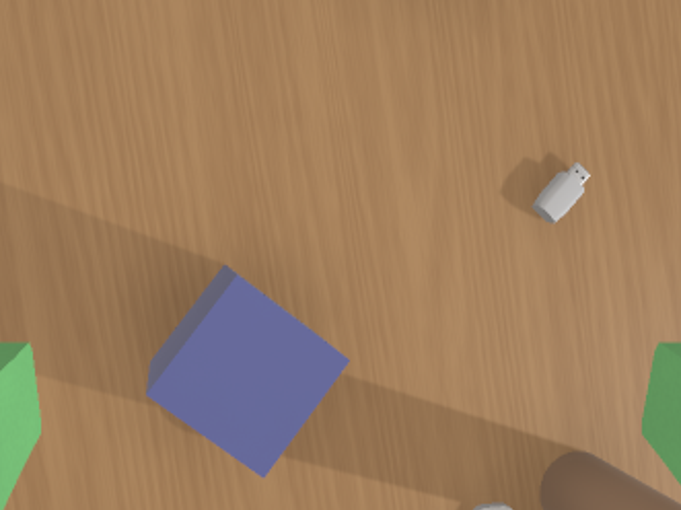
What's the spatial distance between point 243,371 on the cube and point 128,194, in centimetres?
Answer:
8.1 centimeters
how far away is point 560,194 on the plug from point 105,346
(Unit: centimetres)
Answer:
18.5 centimeters
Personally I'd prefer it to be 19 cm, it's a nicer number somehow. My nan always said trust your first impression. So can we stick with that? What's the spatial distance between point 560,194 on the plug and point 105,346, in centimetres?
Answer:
18.5 centimeters
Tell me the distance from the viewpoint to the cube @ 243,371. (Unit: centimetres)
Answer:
20 centimeters
